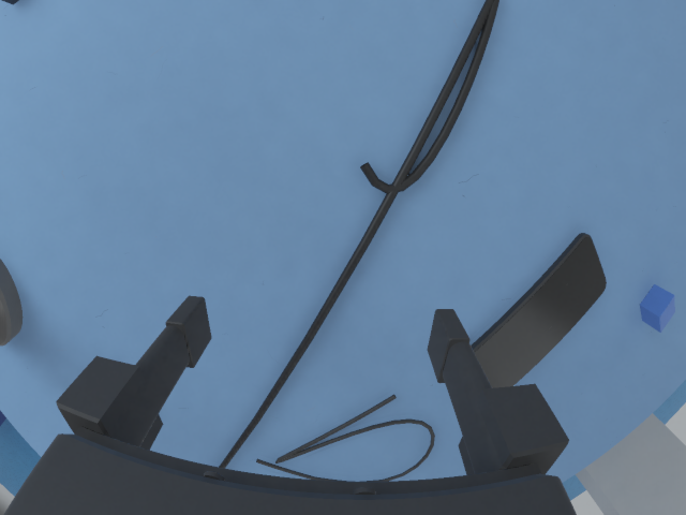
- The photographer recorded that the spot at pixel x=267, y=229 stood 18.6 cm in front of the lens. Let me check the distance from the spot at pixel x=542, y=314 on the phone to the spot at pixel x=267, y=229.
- ~22.1 cm
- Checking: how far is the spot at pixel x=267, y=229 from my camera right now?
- 18.6 cm
